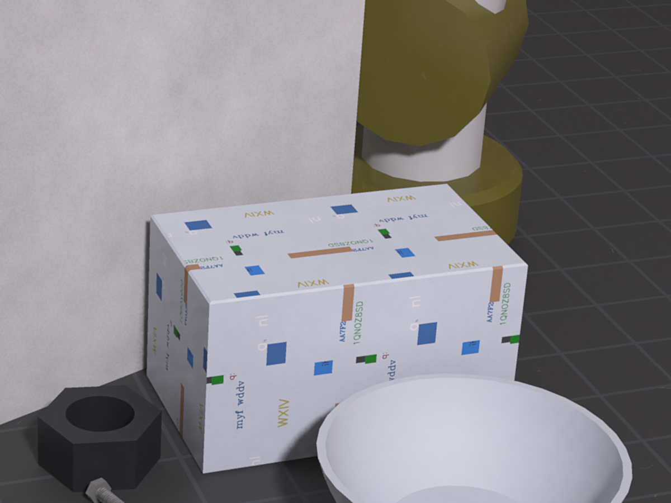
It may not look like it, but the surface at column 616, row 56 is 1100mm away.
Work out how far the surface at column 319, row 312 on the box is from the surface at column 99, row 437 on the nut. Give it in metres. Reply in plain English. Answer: The distance from the surface at column 319, row 312 on the box to the surface at column 99, row 437 on the nut is 0.087m.
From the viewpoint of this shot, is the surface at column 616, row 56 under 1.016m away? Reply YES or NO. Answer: NO
